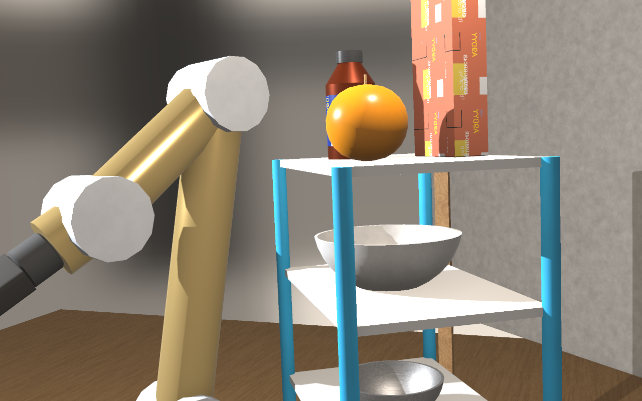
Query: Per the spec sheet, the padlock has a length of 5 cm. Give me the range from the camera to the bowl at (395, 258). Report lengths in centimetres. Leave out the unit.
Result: 68
